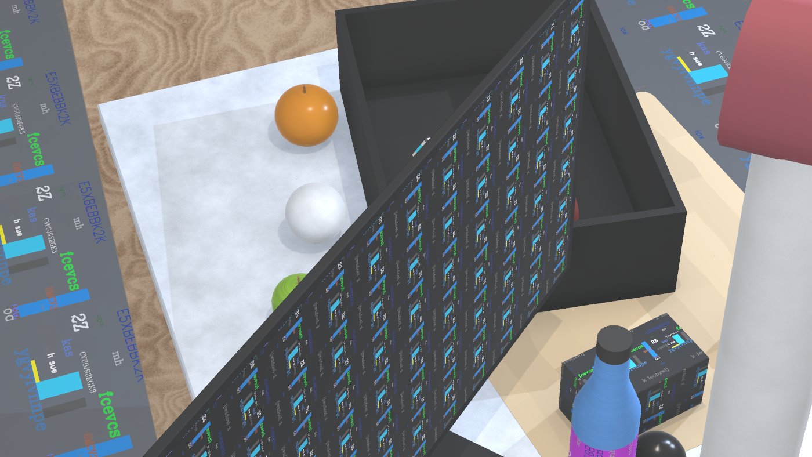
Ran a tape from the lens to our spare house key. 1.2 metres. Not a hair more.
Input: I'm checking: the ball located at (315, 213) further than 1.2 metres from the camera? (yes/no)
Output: Yes
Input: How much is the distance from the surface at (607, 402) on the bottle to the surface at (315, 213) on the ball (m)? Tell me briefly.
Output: Around 0.5 metres, point to point.
